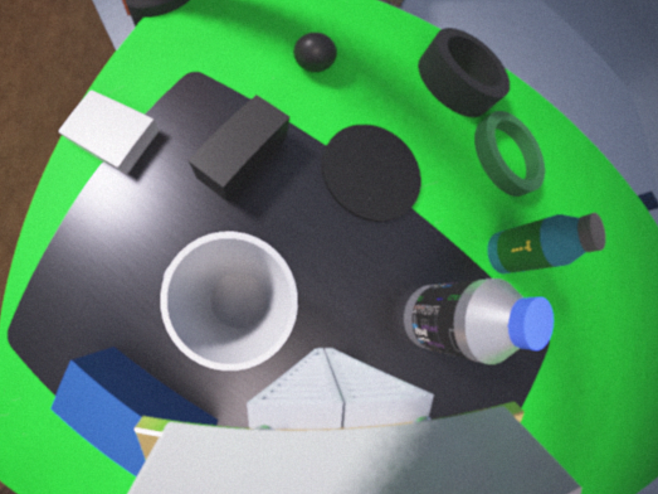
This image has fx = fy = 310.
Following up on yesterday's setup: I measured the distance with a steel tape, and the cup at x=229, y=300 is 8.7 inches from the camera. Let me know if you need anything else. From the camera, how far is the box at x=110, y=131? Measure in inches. about 8 inches
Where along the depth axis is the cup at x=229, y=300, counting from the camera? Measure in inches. 8.7 inches
